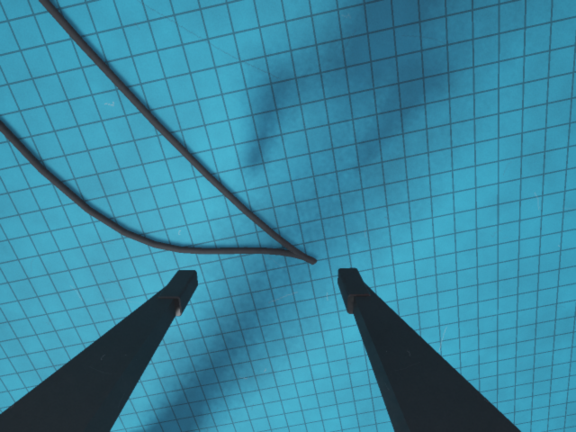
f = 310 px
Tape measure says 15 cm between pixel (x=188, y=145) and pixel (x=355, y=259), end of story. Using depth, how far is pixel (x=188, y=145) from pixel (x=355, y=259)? 15 cm
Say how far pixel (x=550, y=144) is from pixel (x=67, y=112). 33 cm
